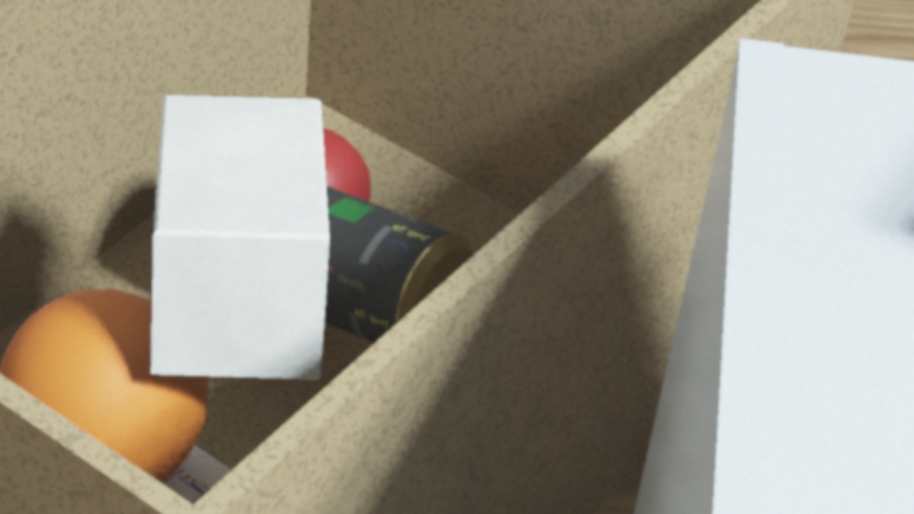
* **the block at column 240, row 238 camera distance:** 0.741 meters
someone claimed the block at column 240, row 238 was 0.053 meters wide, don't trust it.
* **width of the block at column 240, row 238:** 0.056 meters
